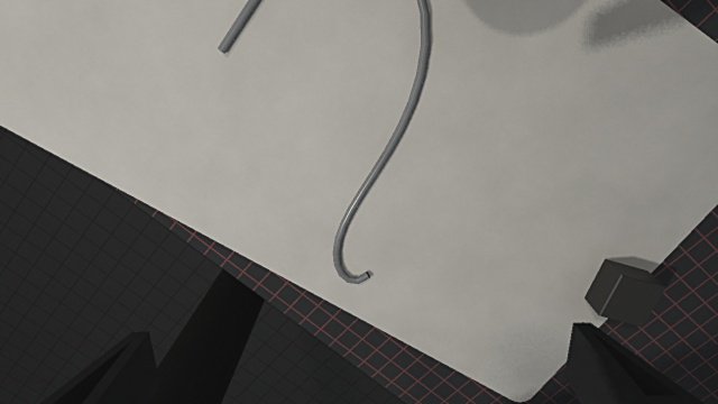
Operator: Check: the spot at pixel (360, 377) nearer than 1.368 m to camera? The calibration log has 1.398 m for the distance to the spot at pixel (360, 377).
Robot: Nope.
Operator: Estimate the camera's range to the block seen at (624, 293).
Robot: 0.375 m.
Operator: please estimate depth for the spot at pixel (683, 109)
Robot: The camera is 0.352 m from the spot at pixel (683, 109).
